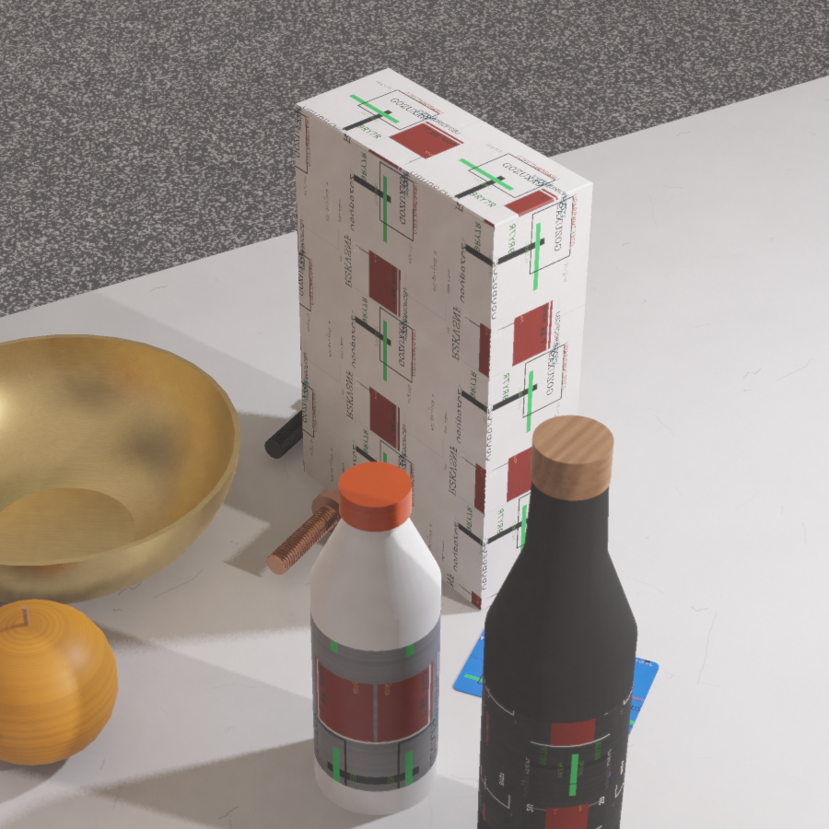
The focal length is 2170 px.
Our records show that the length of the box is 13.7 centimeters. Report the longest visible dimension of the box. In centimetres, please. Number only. 13.7
